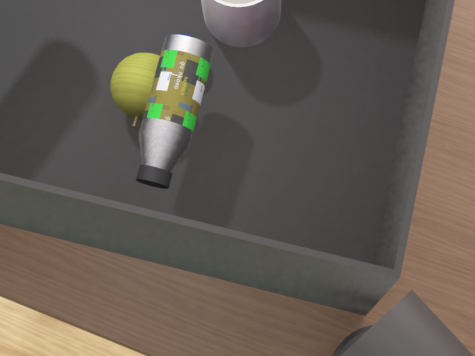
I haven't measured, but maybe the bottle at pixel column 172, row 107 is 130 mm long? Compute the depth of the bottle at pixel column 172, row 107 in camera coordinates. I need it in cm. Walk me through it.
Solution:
Physical size ≈ 13.7 cm
Opposite edges: (151, 186), (191, 37)
Size in pixels = √((191 - 151)² + (186 - 37)²) = 154 px
Focal length ≈ 860 px
Distance = focal length × physical size / size in pixels = 860 × 13.7 / 154 = 76.5 cm
